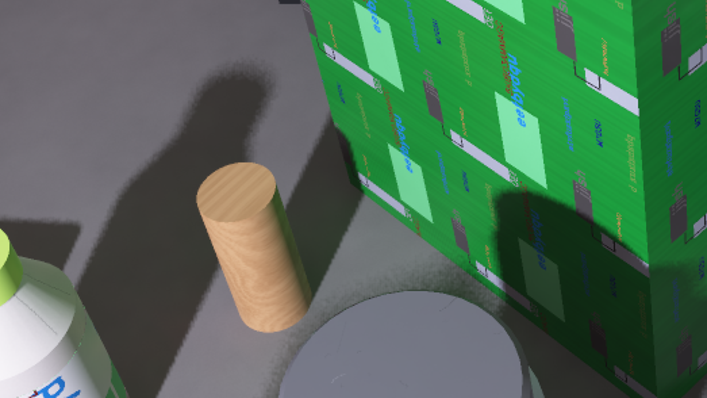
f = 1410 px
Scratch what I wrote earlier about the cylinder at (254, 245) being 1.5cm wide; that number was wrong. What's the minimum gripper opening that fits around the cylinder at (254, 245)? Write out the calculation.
Distance from the camera: about 54.2 cm
Opposite edges: (218, 259), (293, 234)
Span in the image = sqrt((293 - 218)^2 + (259 - 234)^2) = 79 px
Actual span = distance from the camera * span in the image / focal length = 54.2 * 79 / 1410 = 3.0 cm
